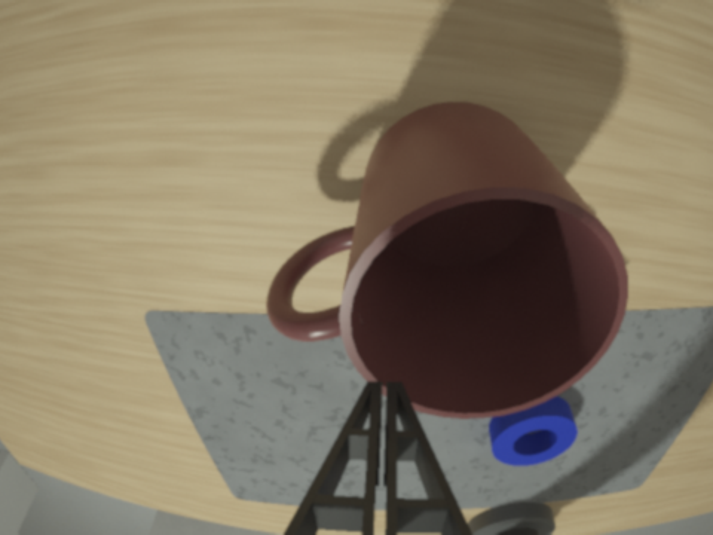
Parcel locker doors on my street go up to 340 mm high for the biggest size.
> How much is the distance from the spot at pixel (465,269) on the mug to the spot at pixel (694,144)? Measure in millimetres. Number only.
137
